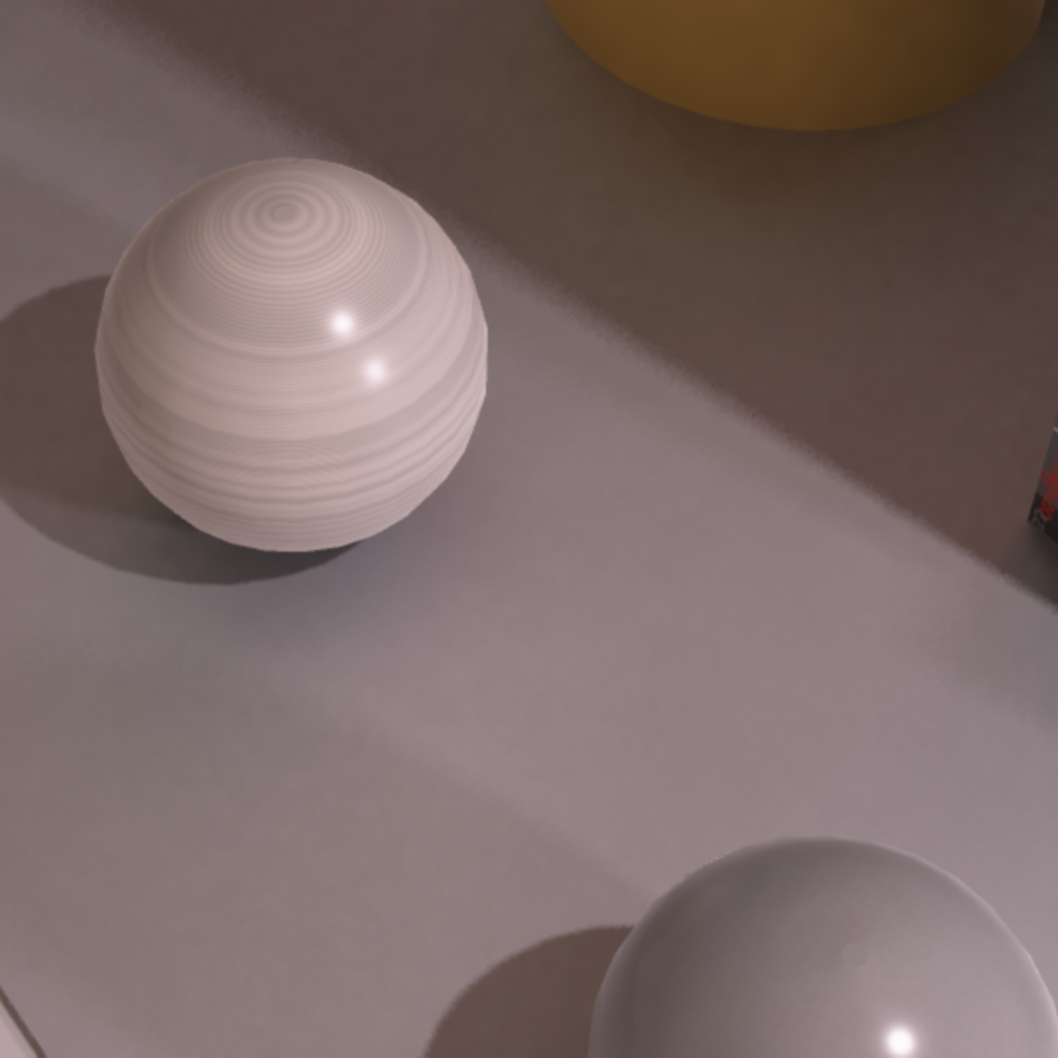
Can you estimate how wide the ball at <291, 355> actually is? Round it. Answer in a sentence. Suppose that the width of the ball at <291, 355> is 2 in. For the ball at <291, 355>, the width is 2 in.
